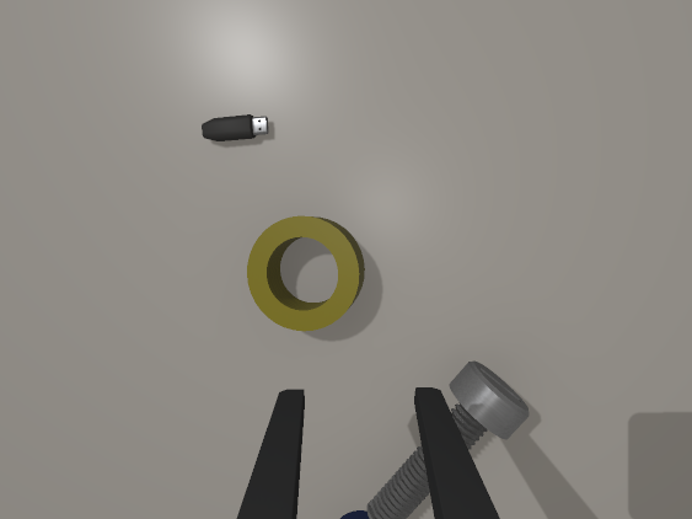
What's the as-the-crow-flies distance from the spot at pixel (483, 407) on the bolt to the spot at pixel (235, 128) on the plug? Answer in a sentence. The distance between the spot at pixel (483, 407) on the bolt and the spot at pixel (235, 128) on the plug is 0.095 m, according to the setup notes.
The segment joining the spot at pixel (483, 407) on the bolt and the spot at pixel (235, 128) on the plug has a length of 0.095 m.

